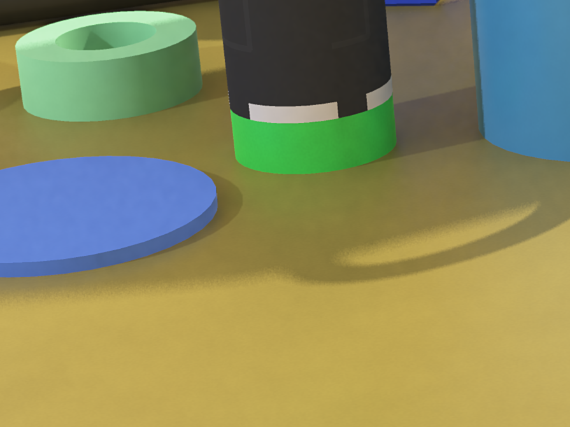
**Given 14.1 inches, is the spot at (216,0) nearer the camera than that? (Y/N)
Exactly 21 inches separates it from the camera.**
N

